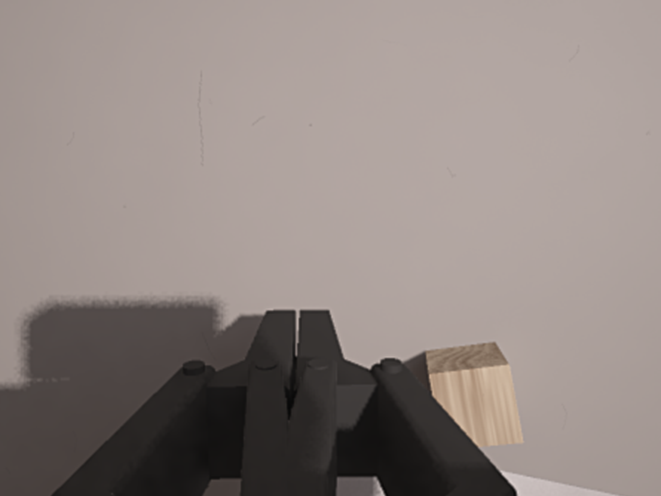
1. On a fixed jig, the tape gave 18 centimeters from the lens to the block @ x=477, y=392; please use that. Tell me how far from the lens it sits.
18 centimeters
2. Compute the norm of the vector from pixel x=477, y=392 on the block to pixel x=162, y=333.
13.2 centimeters
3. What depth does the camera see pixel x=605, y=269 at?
19.6 centimeters
